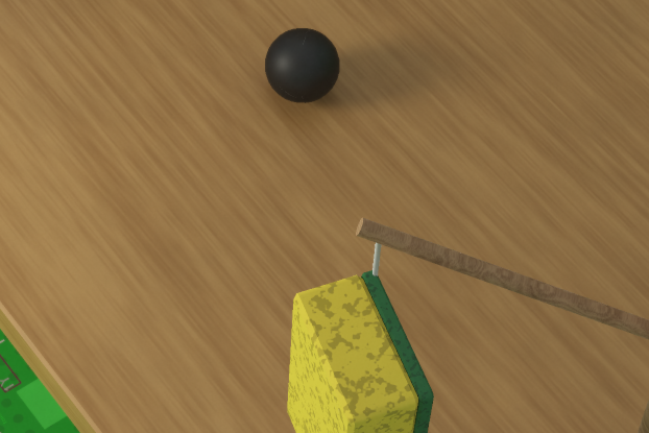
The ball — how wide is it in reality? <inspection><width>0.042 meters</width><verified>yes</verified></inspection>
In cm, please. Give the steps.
True size = 4.2 cm, as given
Answer: 4.2 cm
